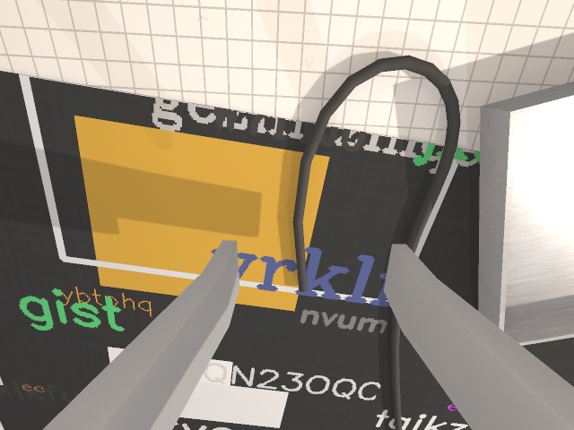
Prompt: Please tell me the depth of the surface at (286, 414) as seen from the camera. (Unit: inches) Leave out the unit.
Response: 8.3

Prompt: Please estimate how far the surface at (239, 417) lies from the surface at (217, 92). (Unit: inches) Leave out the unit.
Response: 8.6

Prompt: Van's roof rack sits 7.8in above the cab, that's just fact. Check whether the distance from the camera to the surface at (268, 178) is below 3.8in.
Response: No

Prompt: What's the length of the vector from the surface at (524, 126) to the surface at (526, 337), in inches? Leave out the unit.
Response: 4.3

